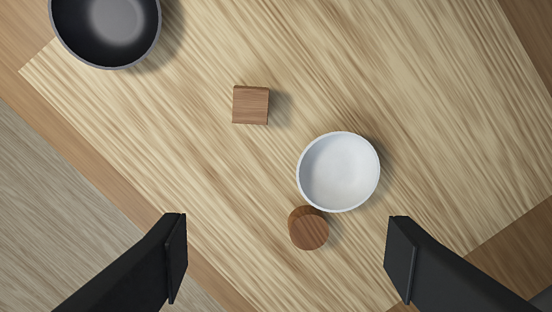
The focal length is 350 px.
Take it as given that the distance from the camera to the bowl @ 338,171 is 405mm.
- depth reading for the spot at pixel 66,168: 1190mm
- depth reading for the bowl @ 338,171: 405mm
